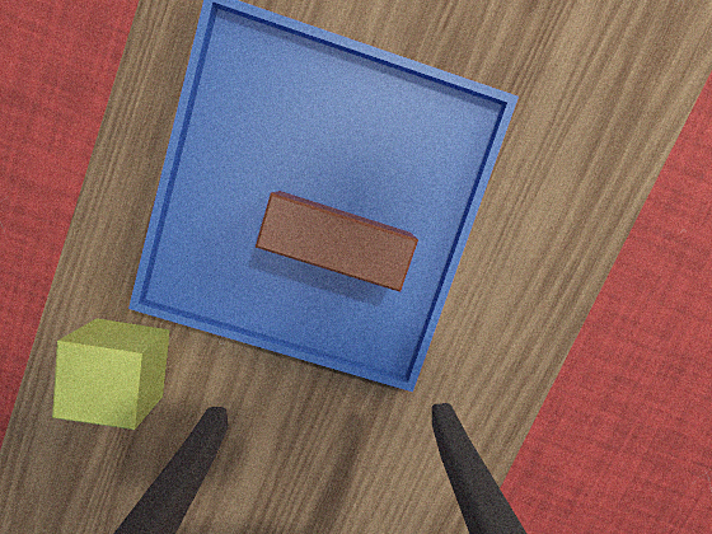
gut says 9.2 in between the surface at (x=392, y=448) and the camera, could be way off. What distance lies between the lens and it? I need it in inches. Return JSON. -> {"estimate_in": 11.3}
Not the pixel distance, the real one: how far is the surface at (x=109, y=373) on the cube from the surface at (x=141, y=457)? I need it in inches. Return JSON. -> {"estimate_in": 3.1}
